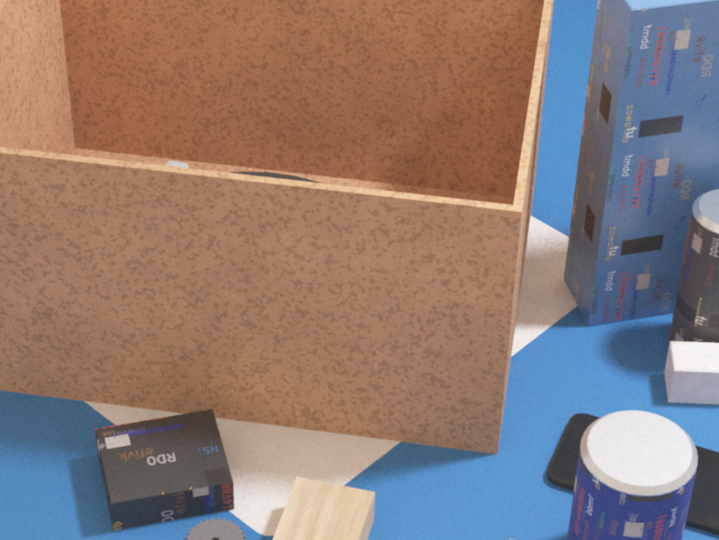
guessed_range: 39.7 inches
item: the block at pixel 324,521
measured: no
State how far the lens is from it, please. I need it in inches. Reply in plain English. Relative to the camera, the block at pixel 324,521 sits at a depth of 46.4 inches.
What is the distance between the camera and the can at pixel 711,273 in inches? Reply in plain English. The depth of the can at pixel 711,273 is 50.4 inches.
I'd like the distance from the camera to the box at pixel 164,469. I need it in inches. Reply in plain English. Along the camera's viewing axis, the box at pixel 164,469 is 47.7 inches out.
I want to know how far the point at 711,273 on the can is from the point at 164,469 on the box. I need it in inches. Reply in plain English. Between the point at 711,273 on the can and the point at 164,469 on the box, the distance is 16.3 inches.
